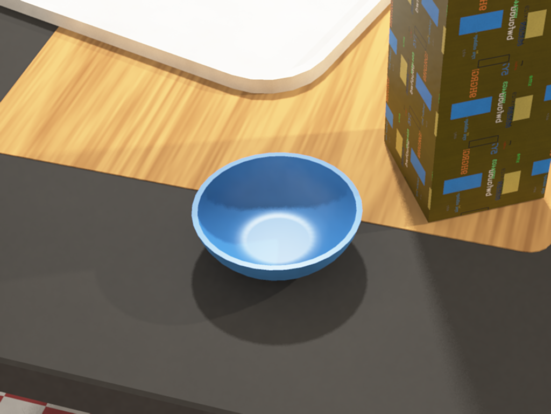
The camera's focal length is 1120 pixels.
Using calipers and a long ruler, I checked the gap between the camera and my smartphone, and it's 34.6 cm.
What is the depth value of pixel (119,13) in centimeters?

About 77.4 cm.

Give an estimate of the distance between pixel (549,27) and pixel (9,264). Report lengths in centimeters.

About 30.7 cm.

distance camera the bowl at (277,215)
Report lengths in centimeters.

About 62.2 cm.

